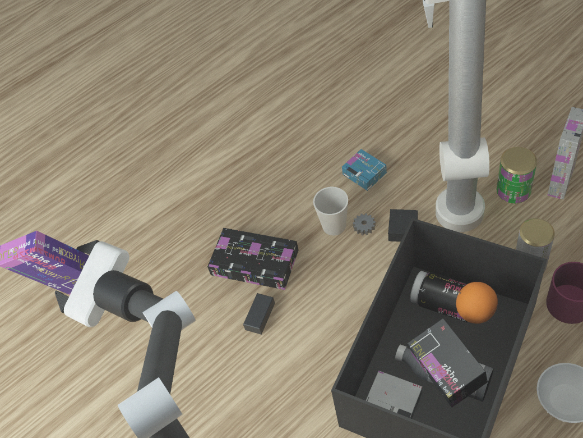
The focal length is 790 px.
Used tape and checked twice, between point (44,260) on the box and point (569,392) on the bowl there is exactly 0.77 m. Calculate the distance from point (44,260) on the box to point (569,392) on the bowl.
0.77 m

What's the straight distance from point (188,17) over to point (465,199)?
0.81 m

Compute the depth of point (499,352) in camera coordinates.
1.21 m

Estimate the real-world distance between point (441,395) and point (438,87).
0.64 m

